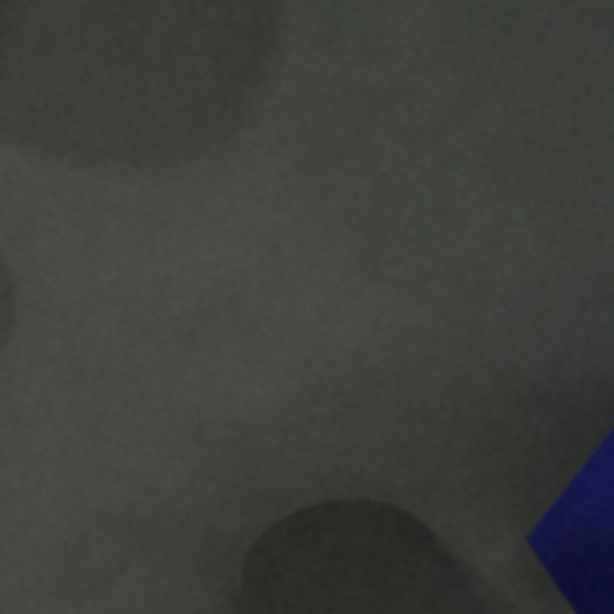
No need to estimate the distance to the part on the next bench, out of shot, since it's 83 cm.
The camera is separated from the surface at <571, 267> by 17.1 cm.
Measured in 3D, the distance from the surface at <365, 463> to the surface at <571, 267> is 6 cm.
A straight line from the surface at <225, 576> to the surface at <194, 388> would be 5.4 cm long.
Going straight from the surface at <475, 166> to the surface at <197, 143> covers 5.4 cm.
